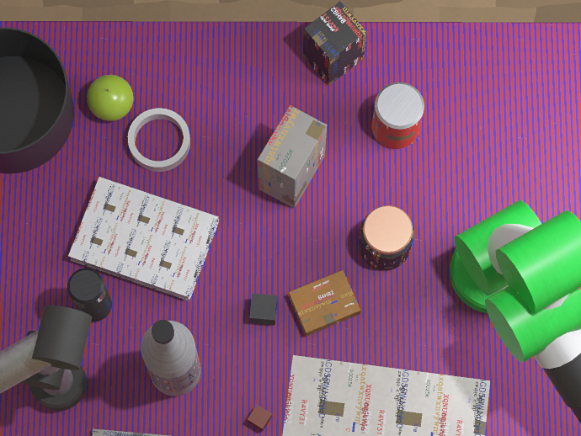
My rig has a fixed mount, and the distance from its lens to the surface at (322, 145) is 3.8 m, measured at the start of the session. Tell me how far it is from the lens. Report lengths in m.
3.8 m

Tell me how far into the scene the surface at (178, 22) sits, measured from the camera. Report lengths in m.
3.99 m

